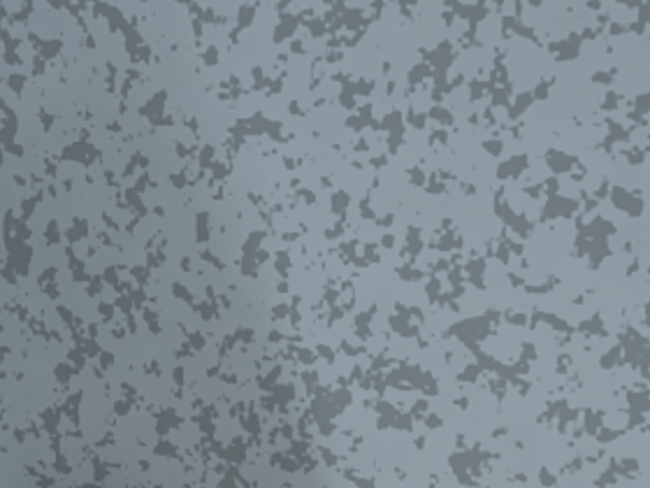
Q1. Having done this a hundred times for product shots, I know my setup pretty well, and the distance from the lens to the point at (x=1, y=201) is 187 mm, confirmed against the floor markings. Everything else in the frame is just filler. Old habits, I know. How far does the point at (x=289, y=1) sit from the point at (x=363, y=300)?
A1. 51 mm

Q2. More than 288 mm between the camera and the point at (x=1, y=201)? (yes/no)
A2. no

